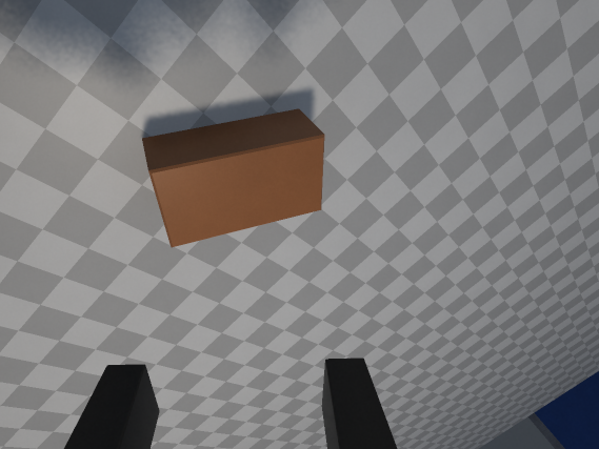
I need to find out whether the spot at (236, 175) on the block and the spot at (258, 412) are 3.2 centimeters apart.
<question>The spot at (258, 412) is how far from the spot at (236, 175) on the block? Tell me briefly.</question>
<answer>About 33.2 centimeters, straight-line.</answer>
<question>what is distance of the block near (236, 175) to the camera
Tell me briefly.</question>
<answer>Maybe 19.3 centimeters.</answer>
